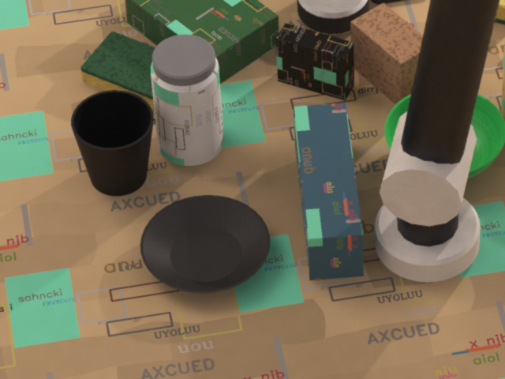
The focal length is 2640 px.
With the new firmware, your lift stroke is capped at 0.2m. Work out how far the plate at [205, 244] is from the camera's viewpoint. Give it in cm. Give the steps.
Actual size: about 13.9 cm
Edge pixels: (140, 244), (269, 244)
Size in pixels = 269 - 140 = 129 px
Depth = focal length * actual size / size in pixels = 2640 * 13.9 / 129 = 284.5 cm
